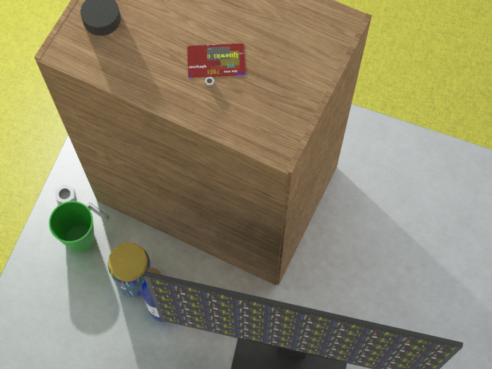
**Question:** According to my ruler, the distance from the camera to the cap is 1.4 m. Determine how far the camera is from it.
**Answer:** 1.4 m

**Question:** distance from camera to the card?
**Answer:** 1.4 m

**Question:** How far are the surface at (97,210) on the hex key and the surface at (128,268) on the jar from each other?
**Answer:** 0.22 m

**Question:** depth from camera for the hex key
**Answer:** 1.96 m

